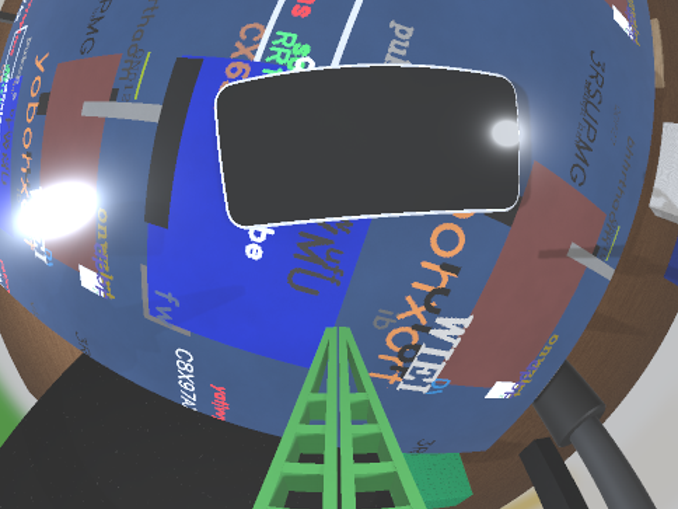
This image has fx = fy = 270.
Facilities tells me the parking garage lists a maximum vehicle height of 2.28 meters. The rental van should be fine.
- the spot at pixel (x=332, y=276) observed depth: 0.15 meters
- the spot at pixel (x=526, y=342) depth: 0.17 meters
